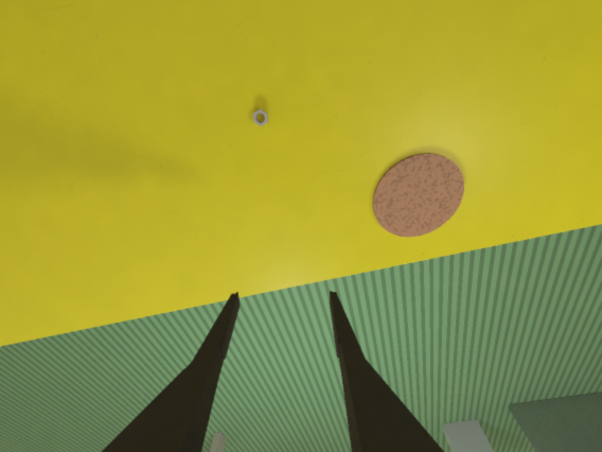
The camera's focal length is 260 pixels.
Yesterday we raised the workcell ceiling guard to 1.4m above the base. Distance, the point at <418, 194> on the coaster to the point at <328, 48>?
Around 0.17m.
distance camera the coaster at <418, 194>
Estimated at 0.283m.
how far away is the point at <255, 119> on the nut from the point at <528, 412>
Roughly 2.574m.
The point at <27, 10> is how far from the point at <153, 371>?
About 1.866m apart.
